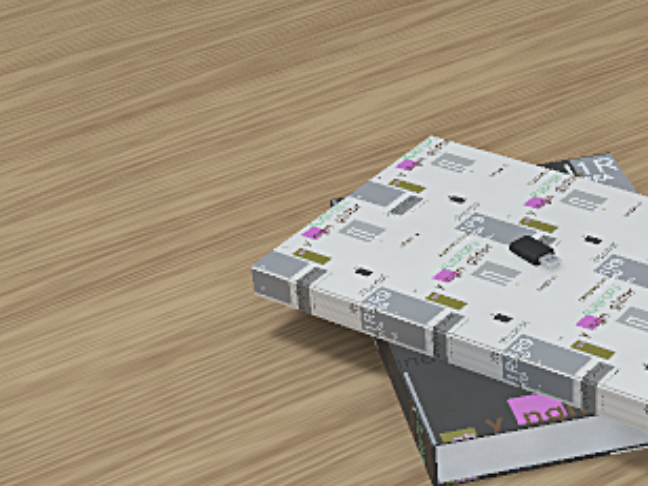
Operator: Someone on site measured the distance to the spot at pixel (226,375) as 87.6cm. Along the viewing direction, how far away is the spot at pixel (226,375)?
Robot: 87.6cm
